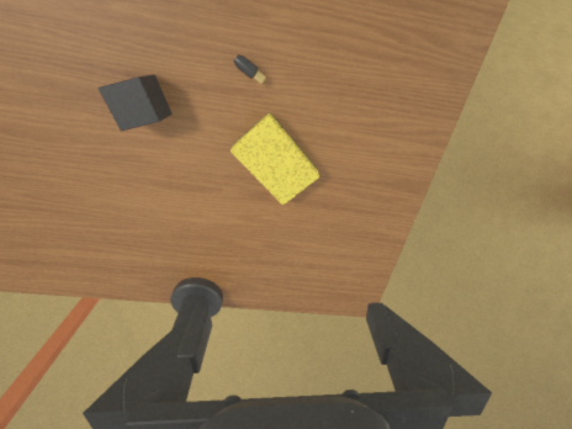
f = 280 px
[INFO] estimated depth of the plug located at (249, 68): 32.8cm
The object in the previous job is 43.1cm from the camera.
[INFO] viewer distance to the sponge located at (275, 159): 36.9cm
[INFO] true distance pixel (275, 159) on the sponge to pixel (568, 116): 166.3cm
